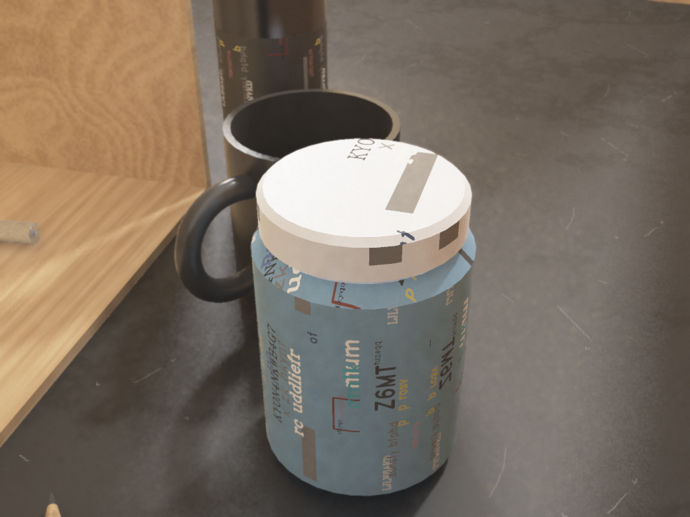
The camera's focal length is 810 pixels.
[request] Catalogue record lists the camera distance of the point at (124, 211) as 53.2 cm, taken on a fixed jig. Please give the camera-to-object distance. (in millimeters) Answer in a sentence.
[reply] Along the camera's viewing axis, the point at (124, 211) is 532 mm out.
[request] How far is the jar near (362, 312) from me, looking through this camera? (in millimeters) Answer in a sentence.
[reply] The camera sees the jar near (362, 312) at a depth of 284 mm.
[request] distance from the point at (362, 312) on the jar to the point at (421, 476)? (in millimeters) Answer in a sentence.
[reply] The segment joining the point at (362, 312) on the jar and the point at (421, 476) has a length of 97 mm.
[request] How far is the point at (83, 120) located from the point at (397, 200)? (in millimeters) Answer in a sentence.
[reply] From the point at (83, 120) to the point at (397, 200) it is 334 mm.
